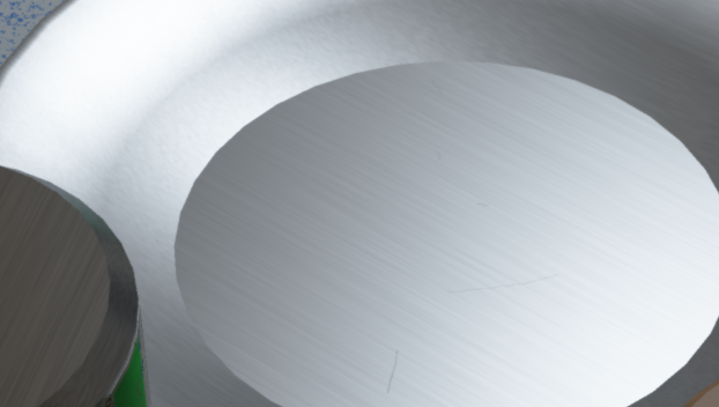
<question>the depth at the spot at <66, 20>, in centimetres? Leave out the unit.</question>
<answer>58</answer>
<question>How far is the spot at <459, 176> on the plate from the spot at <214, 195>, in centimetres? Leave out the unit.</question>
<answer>5.4</answer>
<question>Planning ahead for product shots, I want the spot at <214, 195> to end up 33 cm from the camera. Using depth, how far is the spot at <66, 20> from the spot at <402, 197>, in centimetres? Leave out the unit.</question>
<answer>8.6</answer>
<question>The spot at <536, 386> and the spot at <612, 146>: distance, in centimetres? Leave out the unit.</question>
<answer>7.5</answer>
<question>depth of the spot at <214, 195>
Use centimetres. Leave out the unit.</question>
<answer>56.5</answer>
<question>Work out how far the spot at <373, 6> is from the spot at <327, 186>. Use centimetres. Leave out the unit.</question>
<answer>5.7</answer>
